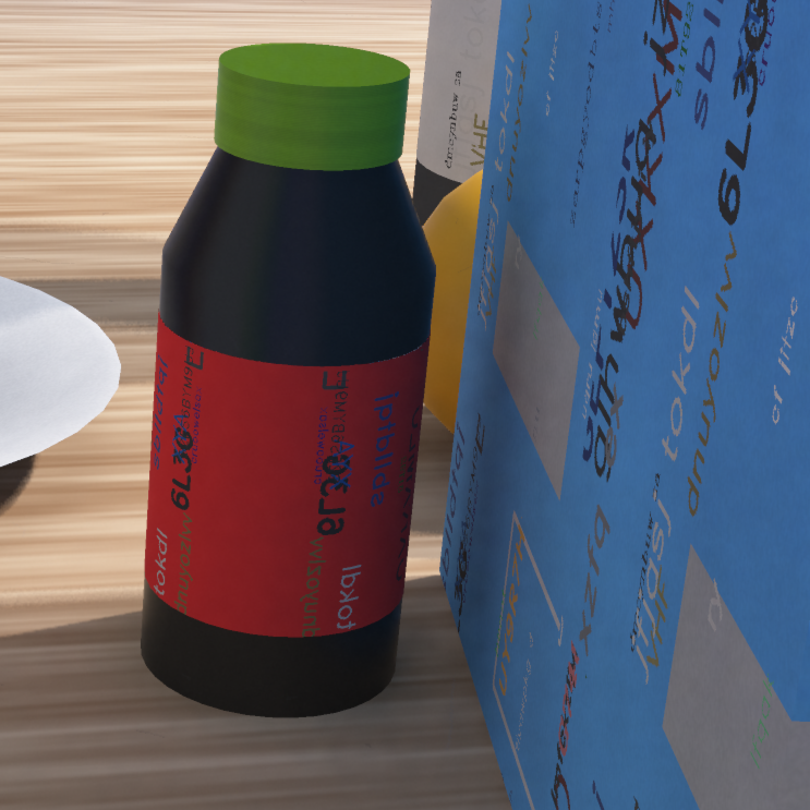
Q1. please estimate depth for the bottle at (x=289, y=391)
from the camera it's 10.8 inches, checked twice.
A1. 10.8 inches

